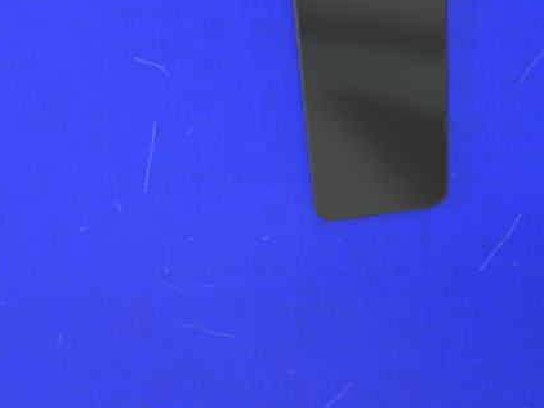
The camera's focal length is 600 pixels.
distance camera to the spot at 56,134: 0.34 m
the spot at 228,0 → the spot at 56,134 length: 0.12 m
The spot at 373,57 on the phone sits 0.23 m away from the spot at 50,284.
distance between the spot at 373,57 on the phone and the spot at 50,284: 0.23 m
